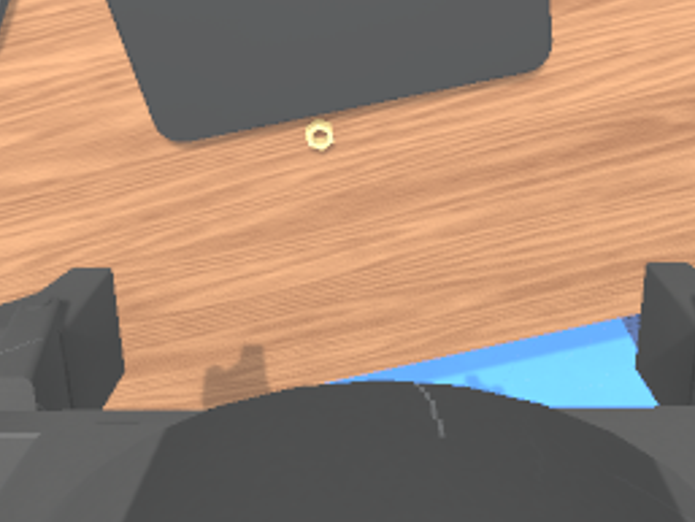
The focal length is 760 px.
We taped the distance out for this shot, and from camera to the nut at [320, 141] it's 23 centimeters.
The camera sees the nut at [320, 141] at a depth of 23 centimeters.
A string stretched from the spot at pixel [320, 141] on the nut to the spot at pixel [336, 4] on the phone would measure 4.5 centimeters.
